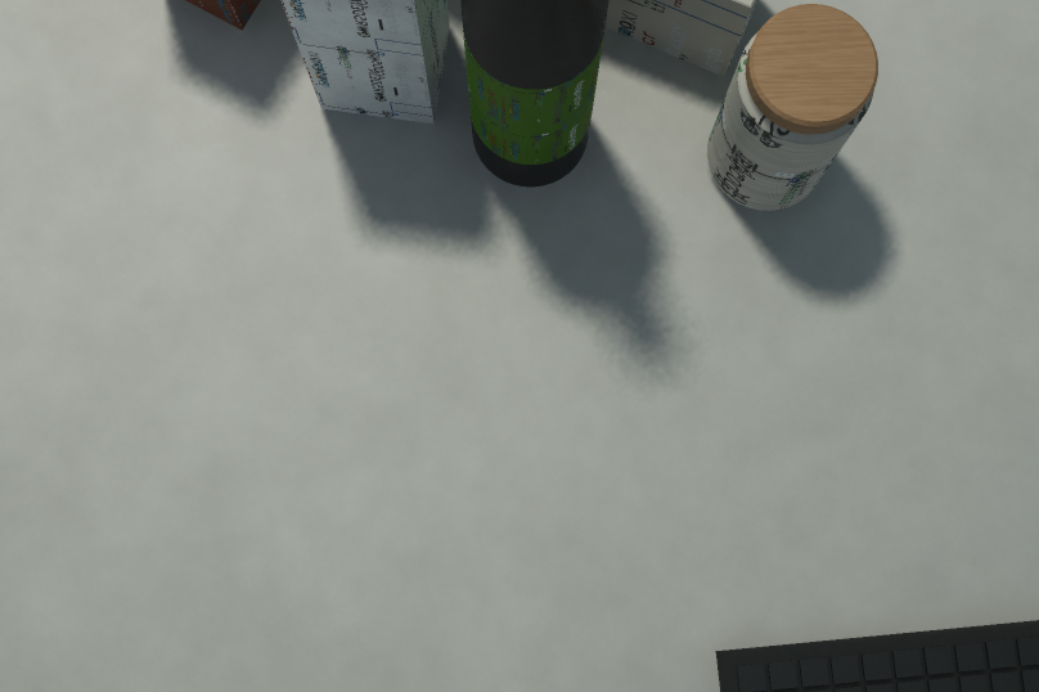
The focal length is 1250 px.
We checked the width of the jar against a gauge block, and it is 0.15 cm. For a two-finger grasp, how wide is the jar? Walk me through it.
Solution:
0.15 cm can't be right, so I'll go by the picture.
Distance ~ 69.1 cm
Endpoints: (736, 70), (844, 142)
Size in pixels = sqrt((844 - 736)**2 + (142 - 70)**2) = 130 px
Actual size = distance * size in pixels / focal length = 69.1 * 130 / 1250 = 7.2 cm
